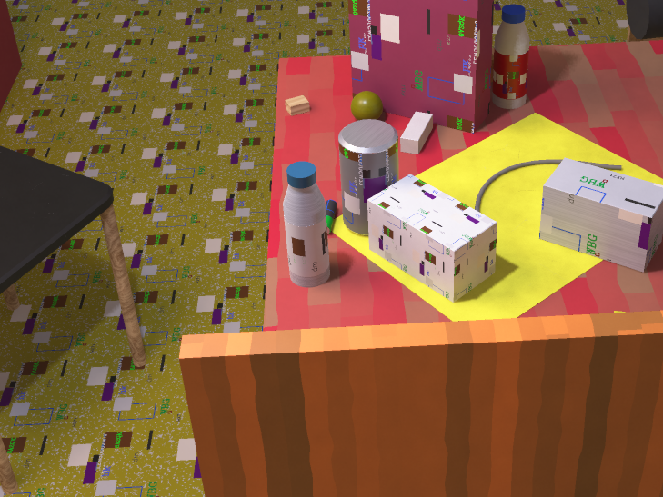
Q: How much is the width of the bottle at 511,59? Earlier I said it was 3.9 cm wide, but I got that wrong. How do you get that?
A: Distance from the camera ≈ 138.3 cm
Endpoints: (493, 56), (527, 57)
Span in the image = √((527 - 493)² + (57 - 56)²) = 34 px
Focal length ≈ 1050 px
Physical span = distance from the camera · span in the image / focal length = 138.3 · 34 / 1050 = 4.5 cm
